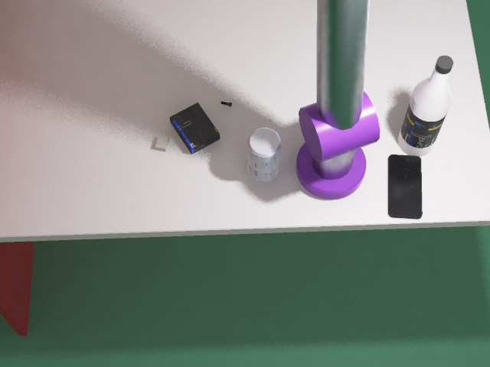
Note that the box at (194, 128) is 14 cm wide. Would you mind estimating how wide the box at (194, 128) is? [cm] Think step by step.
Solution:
Physical size ~ 14.0 cm (your figure)
No estimate is needed, so the answer is 14.0 cm.
